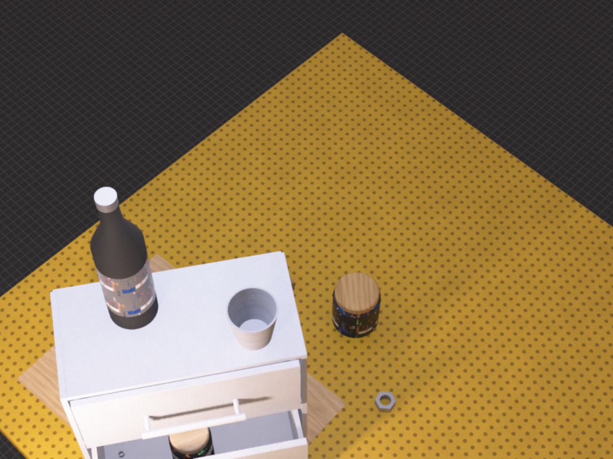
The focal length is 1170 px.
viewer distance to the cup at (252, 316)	1.78 m
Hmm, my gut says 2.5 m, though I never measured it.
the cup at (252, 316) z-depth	1.78 m
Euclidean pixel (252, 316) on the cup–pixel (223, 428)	0.34 m
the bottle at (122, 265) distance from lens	1.62 m
